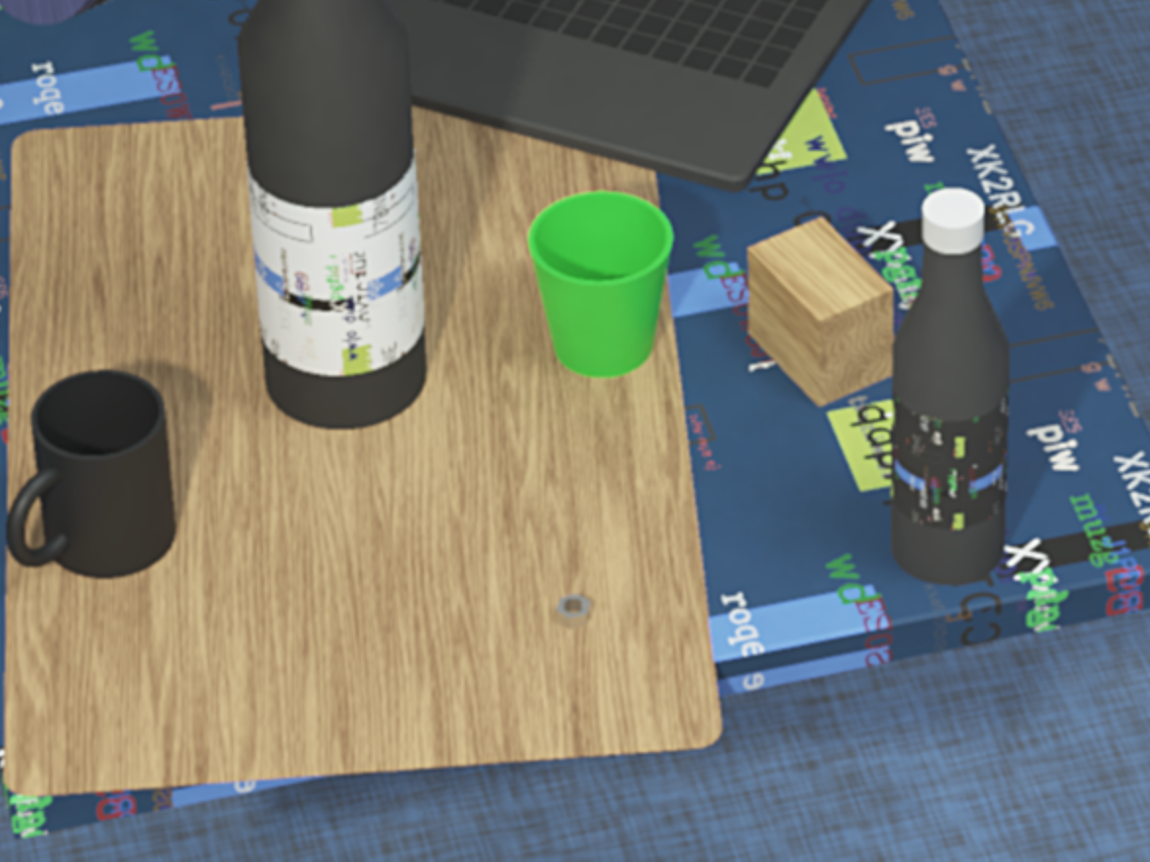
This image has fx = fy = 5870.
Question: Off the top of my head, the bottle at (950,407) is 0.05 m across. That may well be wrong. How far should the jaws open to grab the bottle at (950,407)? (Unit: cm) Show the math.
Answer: Distance from the camera ≈ 297.5 cm
Opposite edges: (891, 385), (1007, 388)
Apparent size = √((1007 - 891)² + (388 - 385)²) = 116 px
True size = distance from the camera · apparent size / focal length = 297.5 · 116 / 5870 = 5.9 cm
